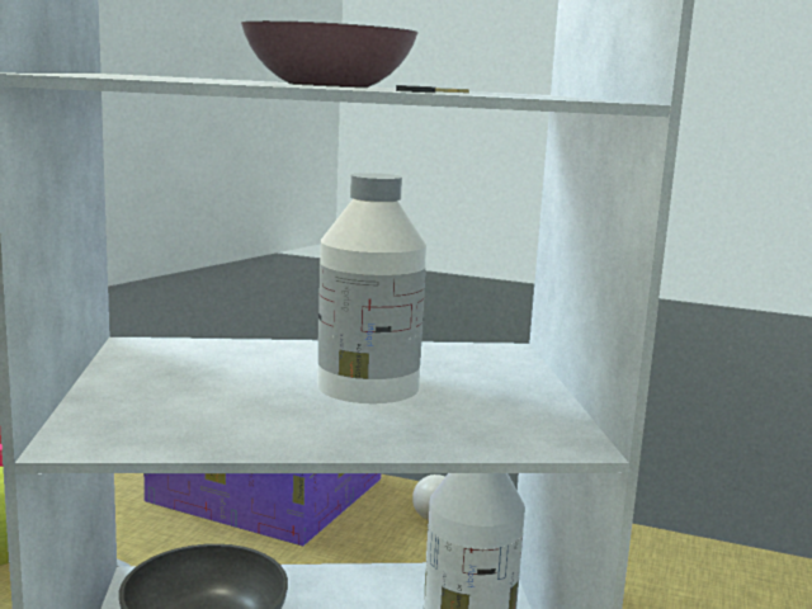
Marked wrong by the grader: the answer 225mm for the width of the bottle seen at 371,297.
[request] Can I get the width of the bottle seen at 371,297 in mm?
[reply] 61
